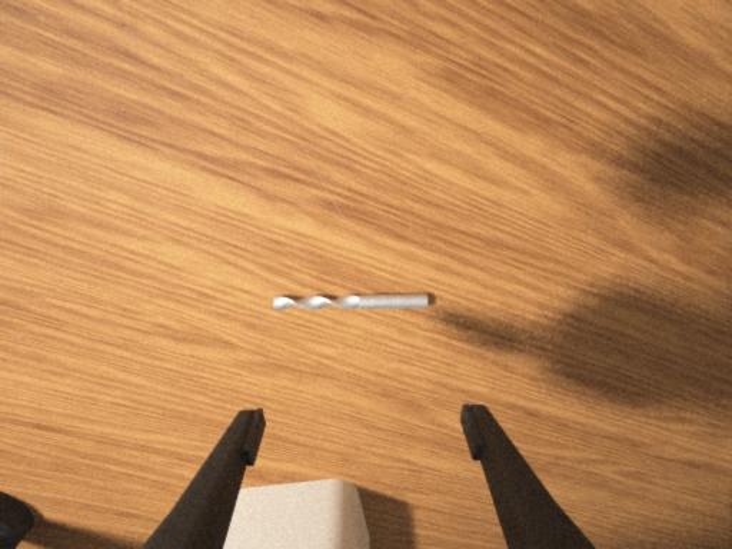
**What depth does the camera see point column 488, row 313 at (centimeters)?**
About 21.3 cm.

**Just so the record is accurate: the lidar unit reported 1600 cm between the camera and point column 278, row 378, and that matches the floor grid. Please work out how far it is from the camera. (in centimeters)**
Roughly 23.4 cm. The 1600 cm figure must have the wrong number or unit.

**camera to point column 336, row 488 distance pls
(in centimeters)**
About 28.2 cm.

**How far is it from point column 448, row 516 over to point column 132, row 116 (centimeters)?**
About 41.3 cm.

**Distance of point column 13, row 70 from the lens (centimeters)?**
About 14.7 cm.

